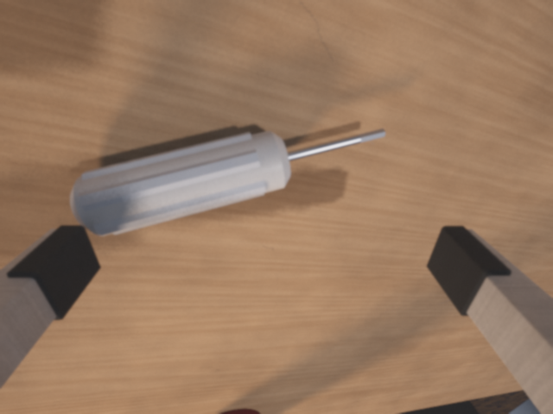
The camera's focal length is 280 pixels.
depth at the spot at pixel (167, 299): 136mm
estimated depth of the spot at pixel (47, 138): 86mm
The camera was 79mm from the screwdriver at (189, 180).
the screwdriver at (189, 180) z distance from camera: 79mm
